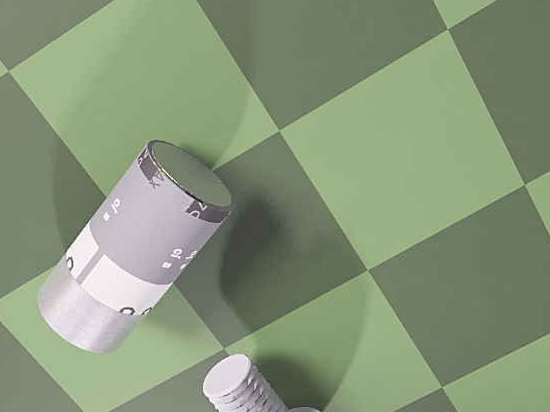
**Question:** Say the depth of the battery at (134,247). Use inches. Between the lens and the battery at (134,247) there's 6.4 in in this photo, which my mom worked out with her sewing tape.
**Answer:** 6.4

